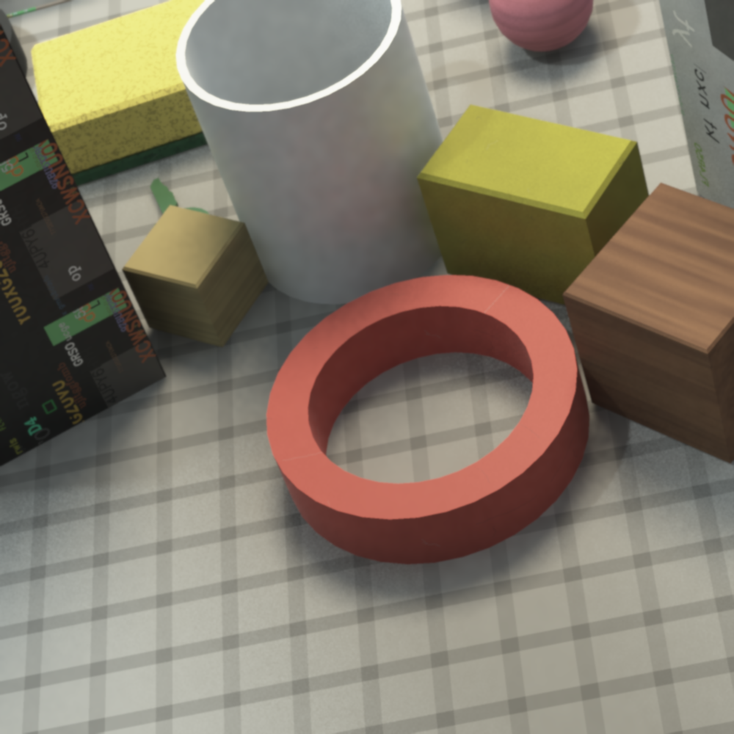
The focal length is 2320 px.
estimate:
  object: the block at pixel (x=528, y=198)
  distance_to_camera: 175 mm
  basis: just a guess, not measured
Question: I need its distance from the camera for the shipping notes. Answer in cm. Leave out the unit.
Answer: 76.7

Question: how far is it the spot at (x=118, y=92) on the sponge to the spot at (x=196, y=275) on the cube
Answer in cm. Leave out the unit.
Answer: 11.5

